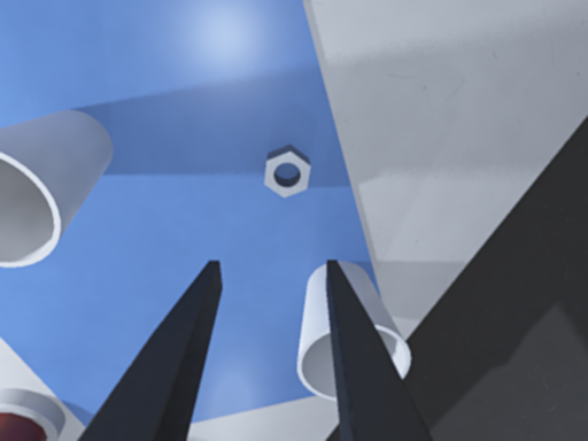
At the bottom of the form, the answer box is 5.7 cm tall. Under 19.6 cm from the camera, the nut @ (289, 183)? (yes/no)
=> No
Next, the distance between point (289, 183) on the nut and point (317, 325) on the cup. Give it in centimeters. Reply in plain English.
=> ~10.8 cm
